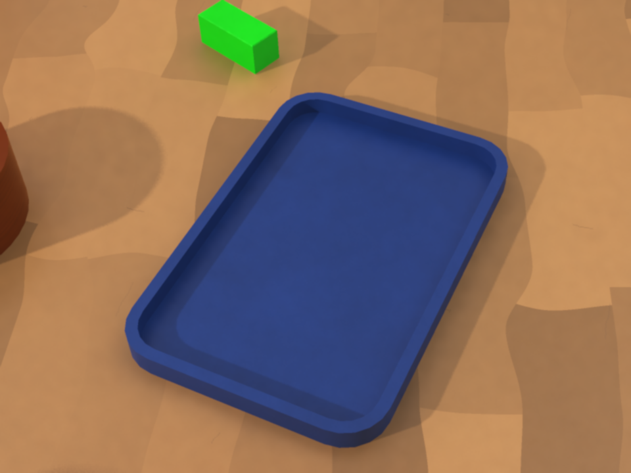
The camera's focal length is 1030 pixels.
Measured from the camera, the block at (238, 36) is 27 in away.
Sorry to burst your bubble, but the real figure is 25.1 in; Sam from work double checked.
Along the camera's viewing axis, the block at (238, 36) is 25.1 in out.
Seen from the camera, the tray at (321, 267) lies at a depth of 21.2 in.
